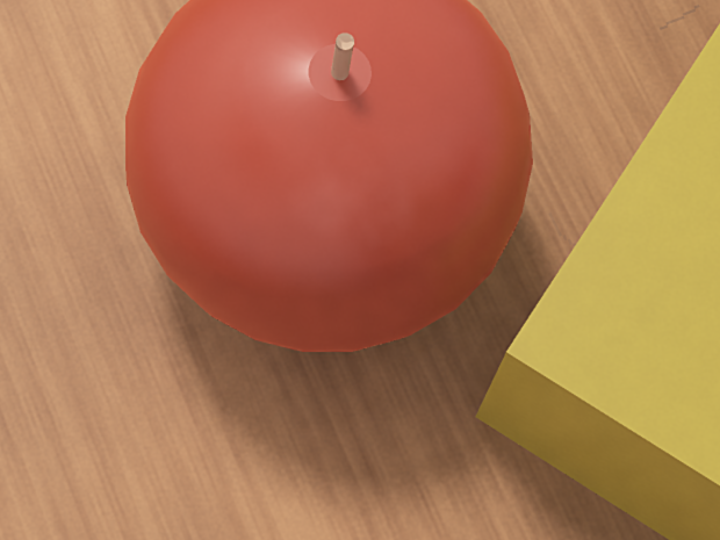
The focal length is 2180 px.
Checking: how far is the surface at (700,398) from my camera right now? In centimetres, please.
31.6 cm
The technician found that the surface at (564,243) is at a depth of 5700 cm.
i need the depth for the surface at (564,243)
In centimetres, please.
About 36.1 cm, going by the photo. Is 5700 cm a typo?
